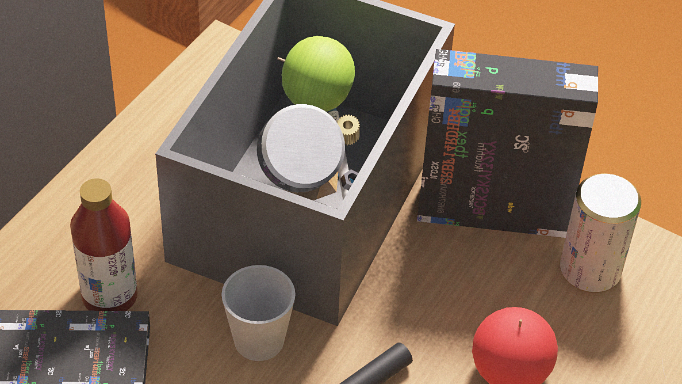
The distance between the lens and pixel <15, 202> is 201 centimetres.
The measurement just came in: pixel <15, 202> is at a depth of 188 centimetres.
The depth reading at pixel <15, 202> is 188 centimetres.
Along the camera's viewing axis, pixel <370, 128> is 163 centimetres out.
